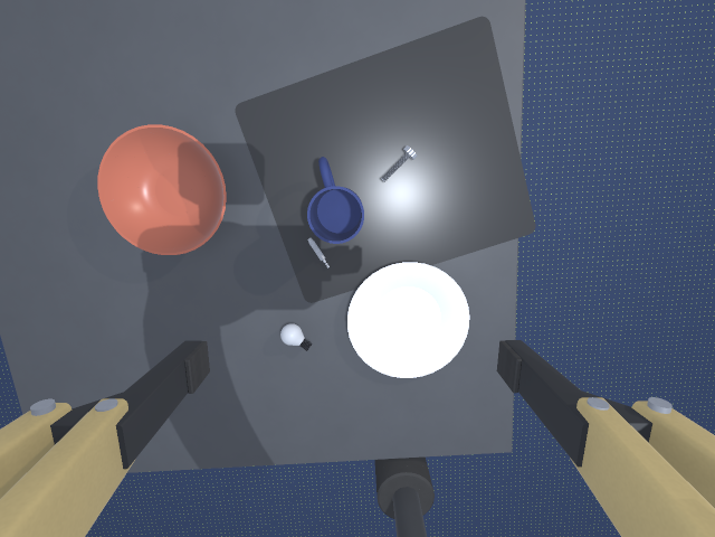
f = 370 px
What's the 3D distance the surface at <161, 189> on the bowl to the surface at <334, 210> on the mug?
9.1in
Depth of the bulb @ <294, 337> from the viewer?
19.9in
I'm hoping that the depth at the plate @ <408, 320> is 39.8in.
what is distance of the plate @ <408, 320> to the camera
20.7in
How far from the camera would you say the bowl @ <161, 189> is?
19.2in
